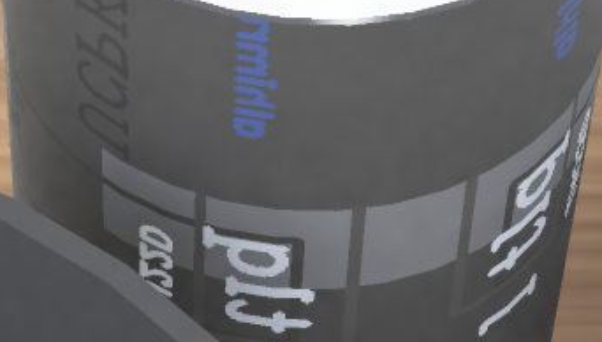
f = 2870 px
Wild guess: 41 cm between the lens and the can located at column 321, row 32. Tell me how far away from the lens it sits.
30.2 cm
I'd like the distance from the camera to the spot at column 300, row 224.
32.8 cm
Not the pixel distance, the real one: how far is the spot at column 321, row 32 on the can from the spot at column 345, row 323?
5.3 cm
